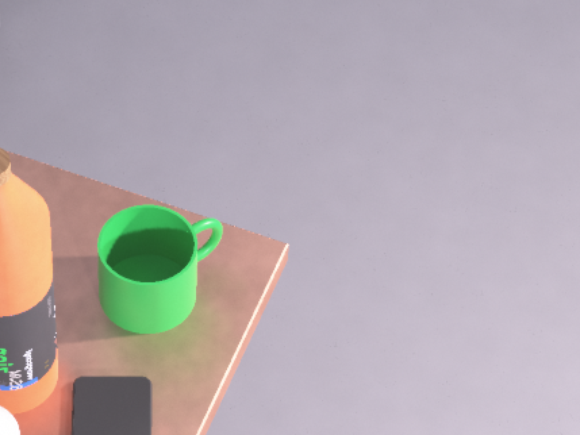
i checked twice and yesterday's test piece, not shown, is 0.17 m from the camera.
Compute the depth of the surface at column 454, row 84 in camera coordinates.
Approximately 3.3 m.
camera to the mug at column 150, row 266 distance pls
Approximately 2.11 m.
